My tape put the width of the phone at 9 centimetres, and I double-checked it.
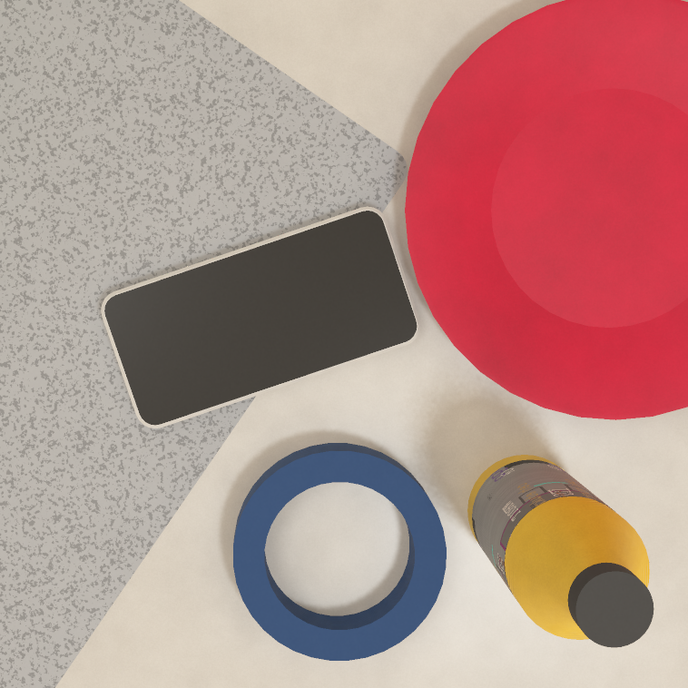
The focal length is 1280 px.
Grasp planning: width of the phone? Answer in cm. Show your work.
Actual span ≈ 9.0 cm, as given
There's nothing to calculate: the width is 9.0 cm.
